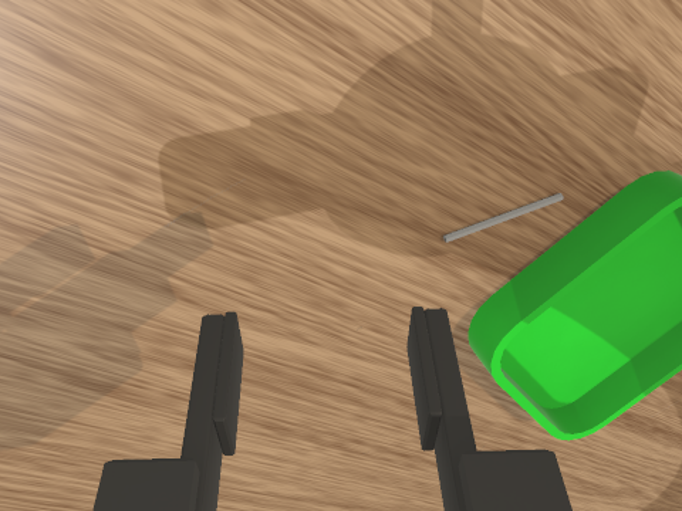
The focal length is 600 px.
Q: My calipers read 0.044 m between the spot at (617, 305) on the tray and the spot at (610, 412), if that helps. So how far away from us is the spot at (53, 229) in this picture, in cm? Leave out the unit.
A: 14.6
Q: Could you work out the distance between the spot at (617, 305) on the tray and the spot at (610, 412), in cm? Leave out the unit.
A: 4.4
